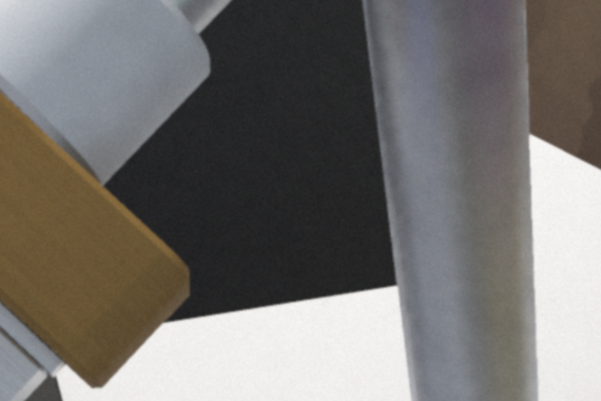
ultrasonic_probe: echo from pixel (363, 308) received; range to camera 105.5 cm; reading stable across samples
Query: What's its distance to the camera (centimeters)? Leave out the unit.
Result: 105.5
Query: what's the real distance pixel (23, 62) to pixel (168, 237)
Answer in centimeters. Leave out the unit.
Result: 32.7
